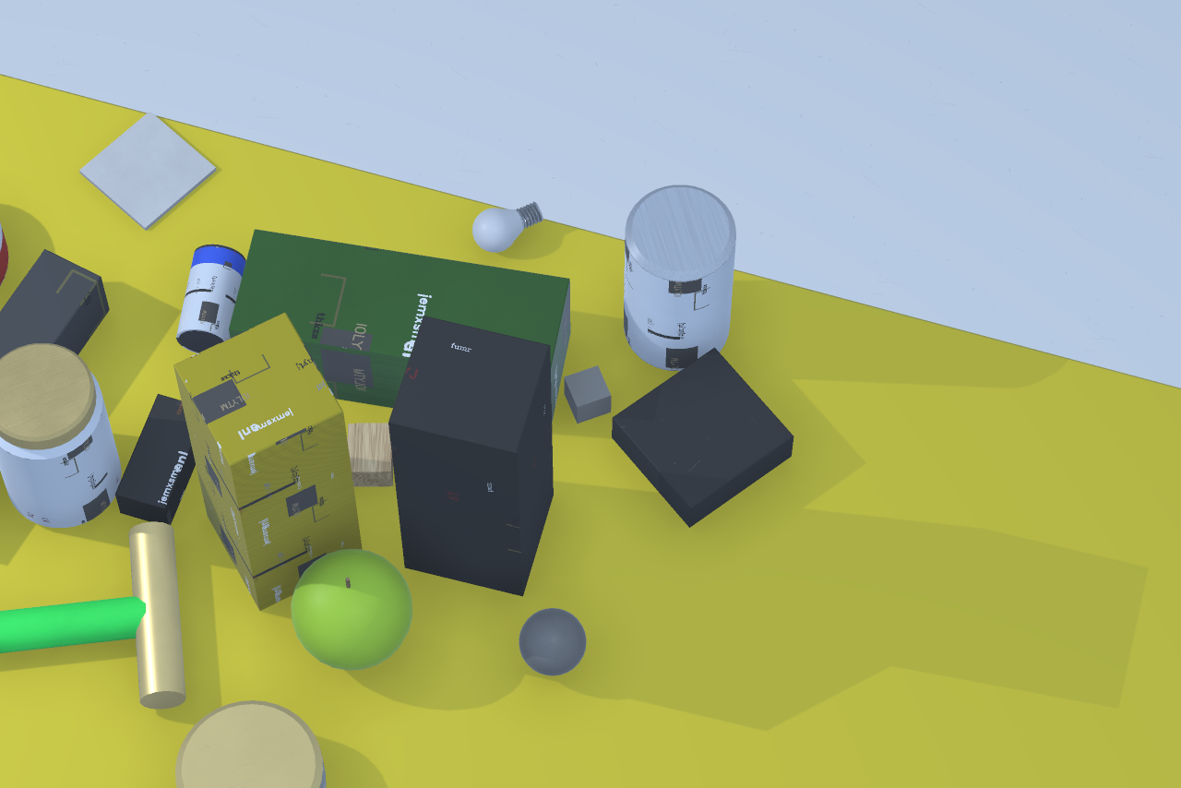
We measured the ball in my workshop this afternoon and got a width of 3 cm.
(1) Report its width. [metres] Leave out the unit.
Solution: 0.03
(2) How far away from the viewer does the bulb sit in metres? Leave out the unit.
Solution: 1.7
